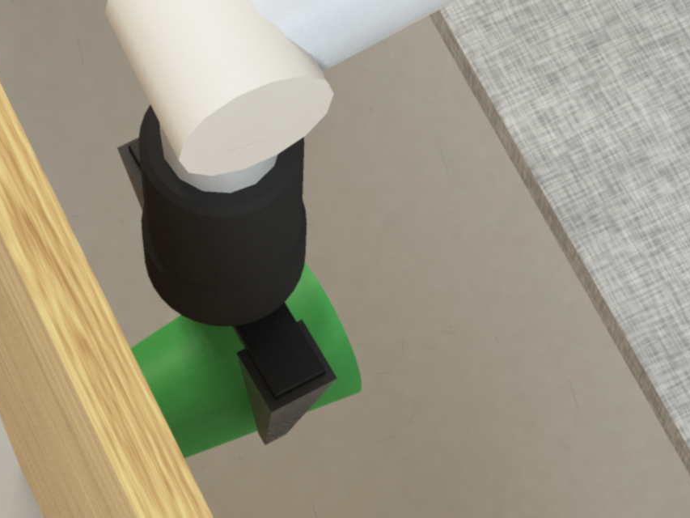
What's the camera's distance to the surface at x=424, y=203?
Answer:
88.4 inches
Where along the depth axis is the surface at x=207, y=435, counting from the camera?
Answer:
48.1 inches
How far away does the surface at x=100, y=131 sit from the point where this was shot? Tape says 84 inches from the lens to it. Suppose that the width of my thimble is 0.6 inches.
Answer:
84 inches
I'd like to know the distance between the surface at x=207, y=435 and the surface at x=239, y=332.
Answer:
4.5 inches
